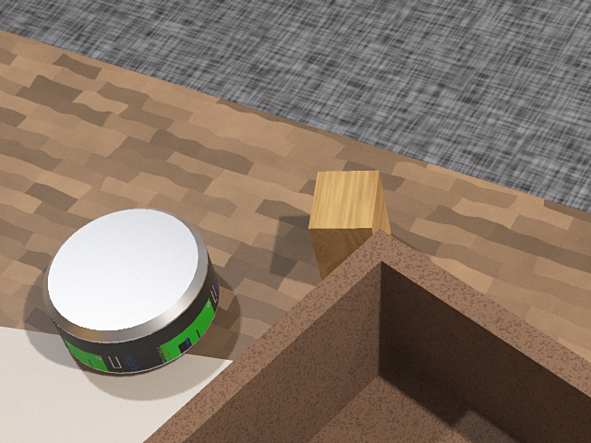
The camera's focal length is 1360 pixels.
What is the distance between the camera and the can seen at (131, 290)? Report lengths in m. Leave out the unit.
0.664
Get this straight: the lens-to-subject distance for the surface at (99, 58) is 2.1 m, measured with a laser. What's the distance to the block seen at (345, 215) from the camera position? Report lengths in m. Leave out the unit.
0.705
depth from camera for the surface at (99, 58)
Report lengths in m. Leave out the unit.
2.1
